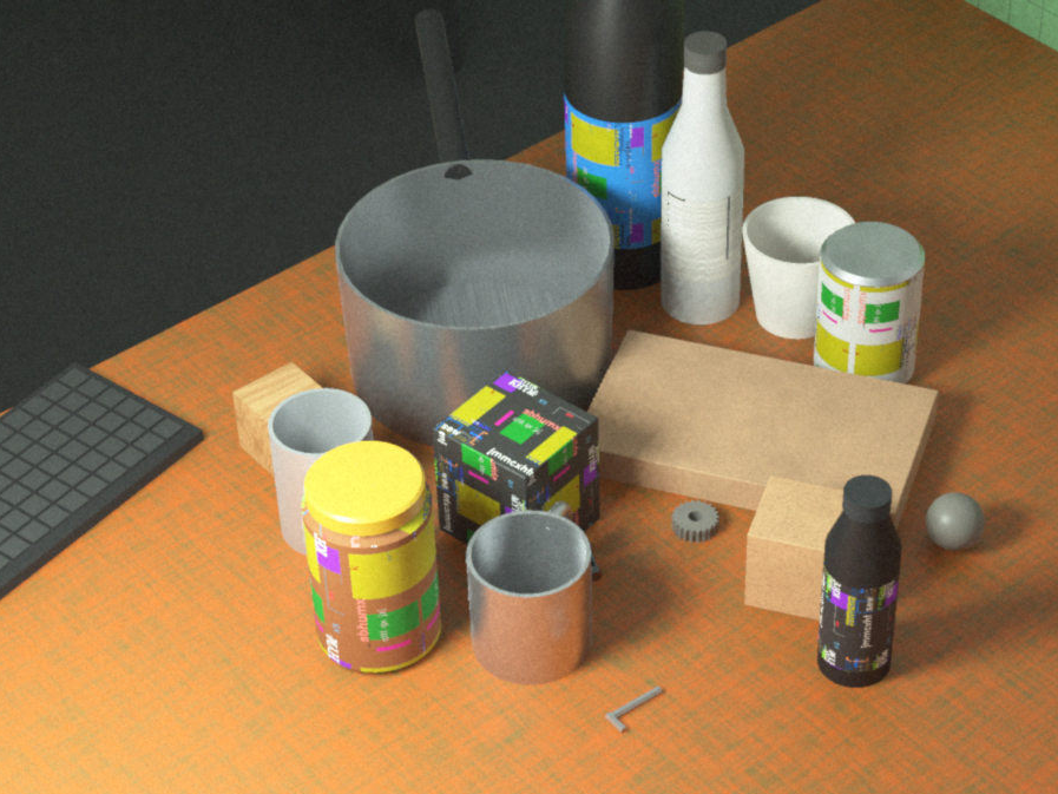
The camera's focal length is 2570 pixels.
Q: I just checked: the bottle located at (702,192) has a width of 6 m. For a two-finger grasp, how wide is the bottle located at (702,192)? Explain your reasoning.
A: 6 m can't be right, so I'll go by the picture.
Depth ≈ 186.7 cm
Endpoints: (662, 177), (743, 177)
Apparent size = 743 − 662 = 81 px
True size = depth × apparent size ÷ focal length = 186.7 × 81 ÷ 2570 = 5.9 cm
